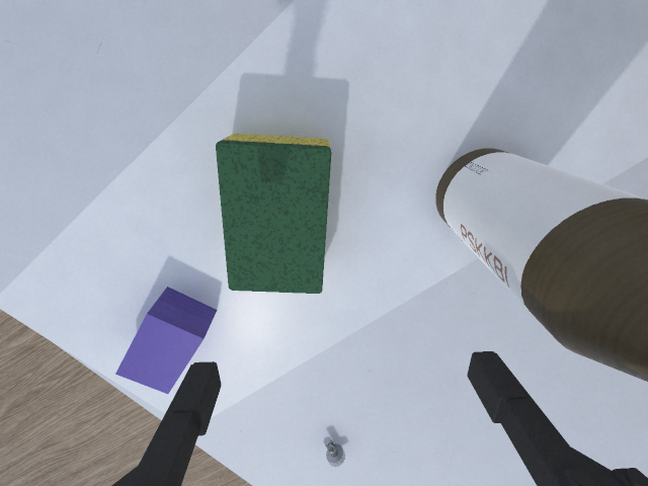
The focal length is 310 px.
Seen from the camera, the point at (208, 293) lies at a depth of 24.7 cm.
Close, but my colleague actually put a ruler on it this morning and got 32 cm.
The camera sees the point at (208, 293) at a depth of 32 cm.
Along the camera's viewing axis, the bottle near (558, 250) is 14.1 cm out.
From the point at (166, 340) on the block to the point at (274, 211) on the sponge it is 16.9 cm.
